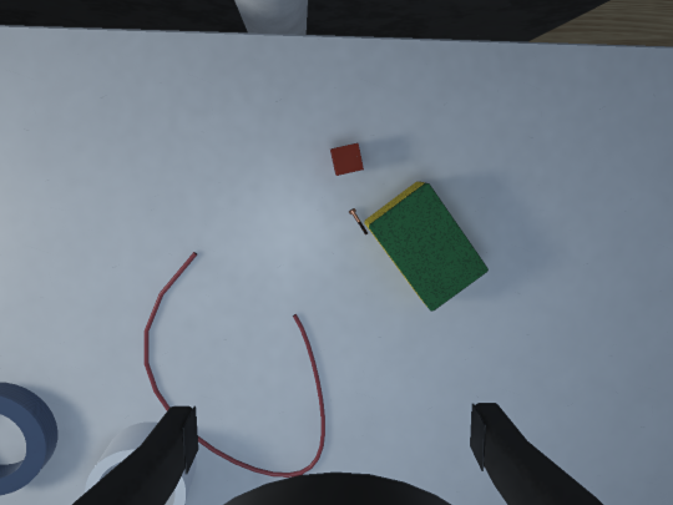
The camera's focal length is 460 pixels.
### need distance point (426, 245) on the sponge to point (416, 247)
roughly 10 mm

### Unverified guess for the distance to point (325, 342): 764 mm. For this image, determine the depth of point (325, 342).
roughly 498 mm

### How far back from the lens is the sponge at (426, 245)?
roughly 445 mm

